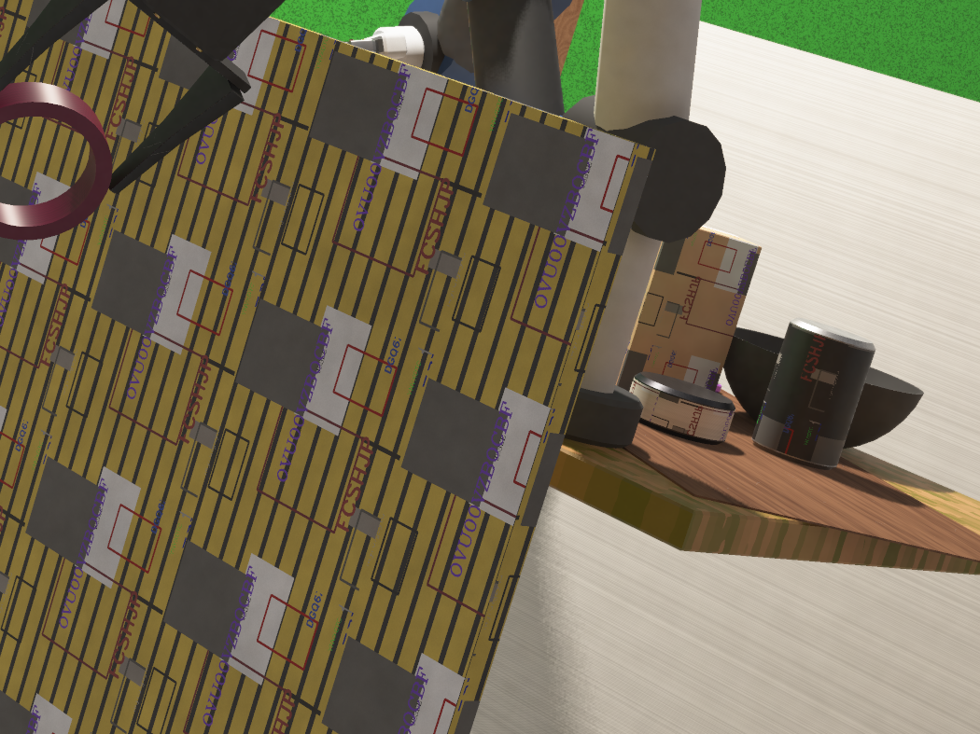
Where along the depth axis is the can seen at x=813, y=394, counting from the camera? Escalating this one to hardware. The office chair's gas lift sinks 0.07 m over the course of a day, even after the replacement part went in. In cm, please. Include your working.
True size ≈ 7.2 cm
Edge pixels: (771, 380), (855, 408)
Apparent size = √((855 − 771)² + (408 − 380)²) = 89 px
Focal length ≈ 2340 px
Distance = focal length × true size / apparent size = 2340 × 7.2 / 89 = 189.3 cm
